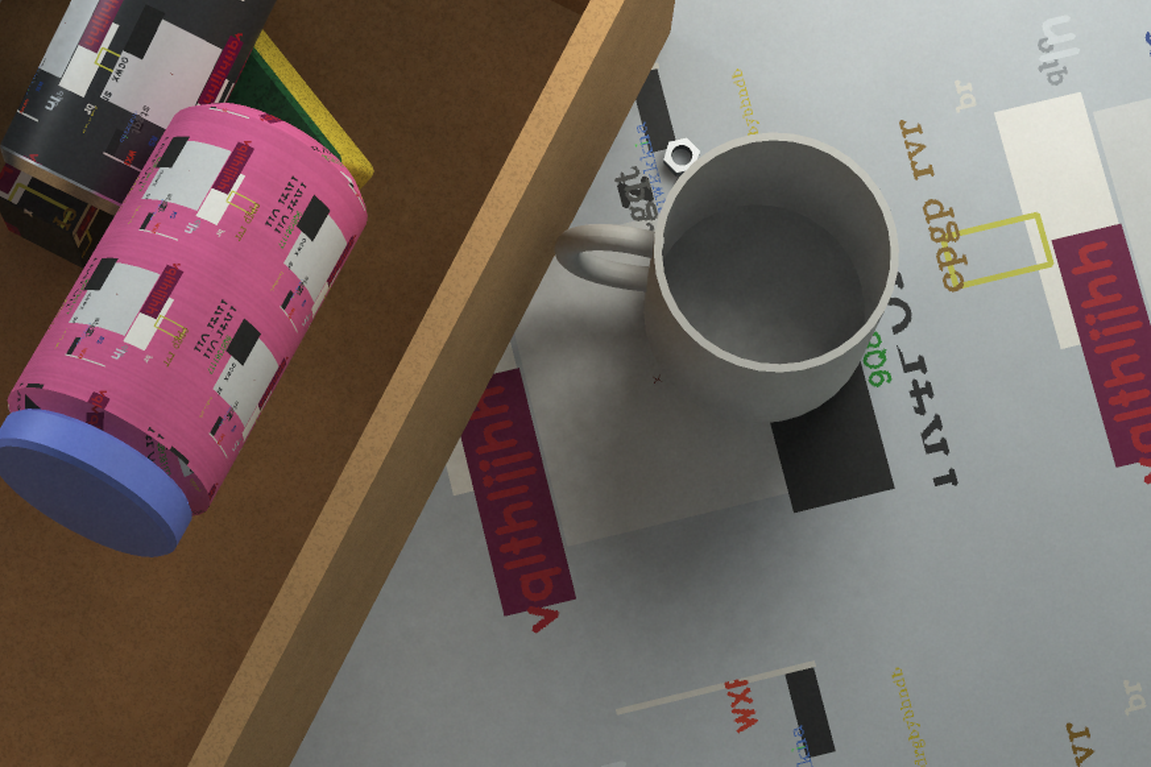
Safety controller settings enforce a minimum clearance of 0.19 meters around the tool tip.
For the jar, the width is 0.08 meters.
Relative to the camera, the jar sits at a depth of 1.28 meters.
